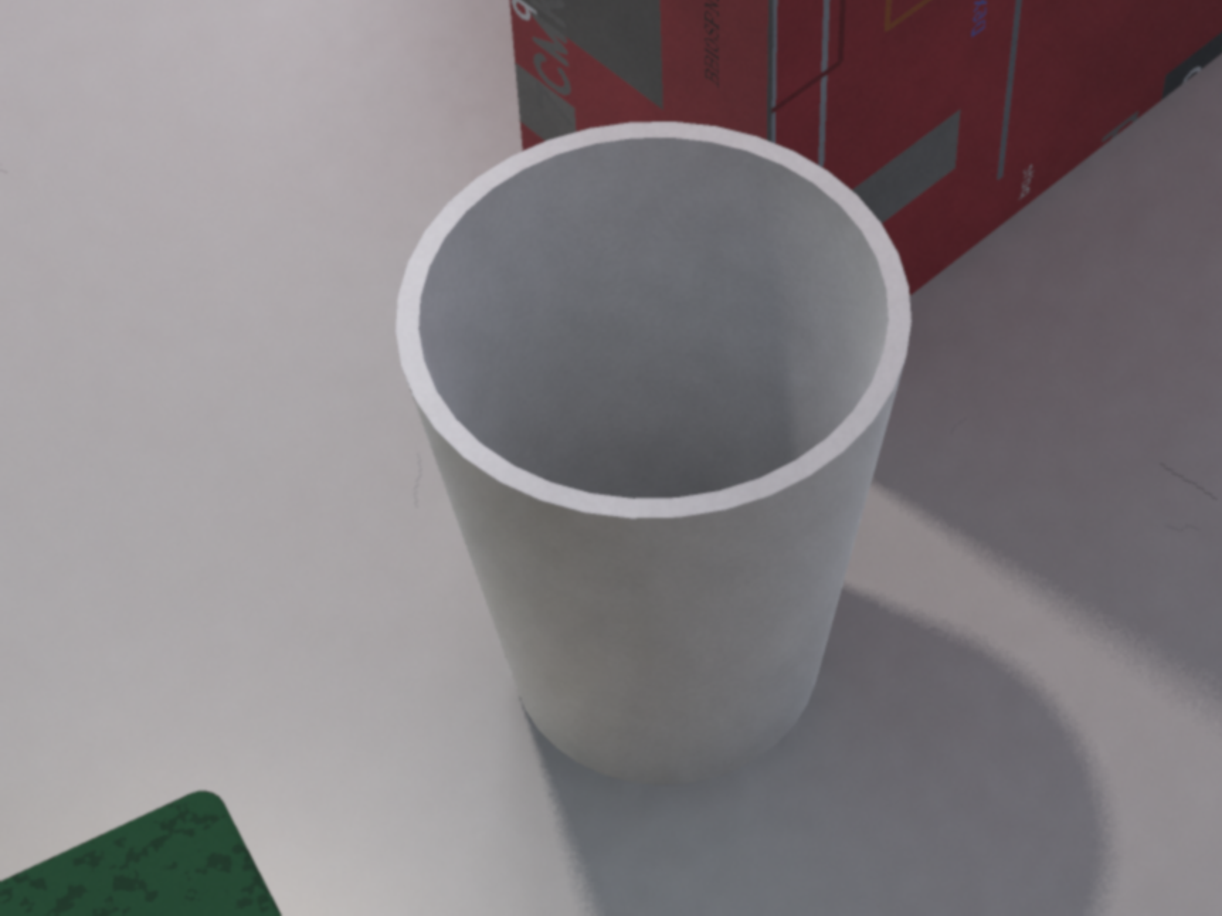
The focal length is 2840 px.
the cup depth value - 43 cm
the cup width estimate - 6 cm
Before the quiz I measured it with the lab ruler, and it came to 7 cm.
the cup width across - 7 cm
